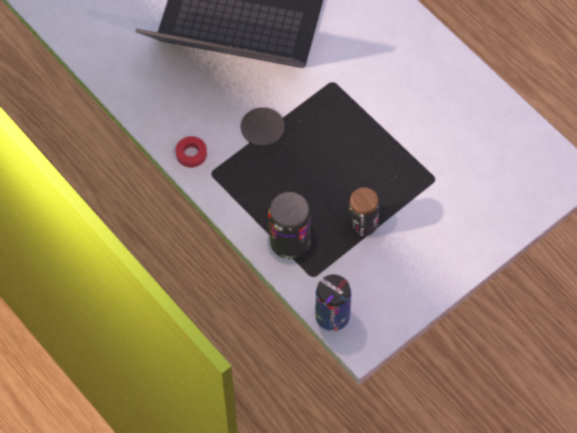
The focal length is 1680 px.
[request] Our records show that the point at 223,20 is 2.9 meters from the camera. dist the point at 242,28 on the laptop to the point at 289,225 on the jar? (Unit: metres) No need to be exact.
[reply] 0.5 meters
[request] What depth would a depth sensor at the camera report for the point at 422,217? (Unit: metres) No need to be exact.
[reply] 2.7 meters
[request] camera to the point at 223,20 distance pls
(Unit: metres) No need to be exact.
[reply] 2.9 meters
